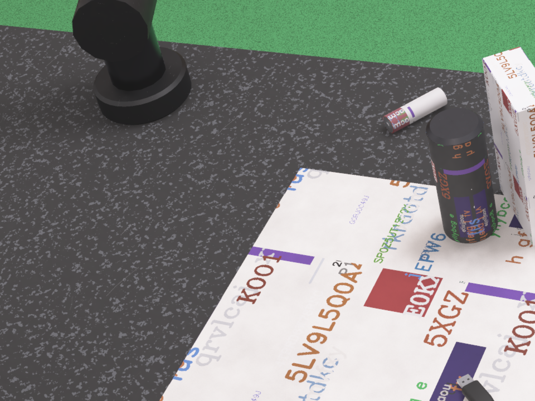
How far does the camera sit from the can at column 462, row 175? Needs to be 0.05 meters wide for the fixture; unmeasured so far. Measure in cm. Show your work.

Real size ~ 5.2 cm
Edge pixels: (435, 179), (490, 171)
Size in the image = sqrt((490 - 435)**2 + (179 - 171)**2) = 56 px
Focal length ~ 1460 px
Distance = focal length * real size / size in the image = 1460 * 5.2 / 56 = 135.6 cm
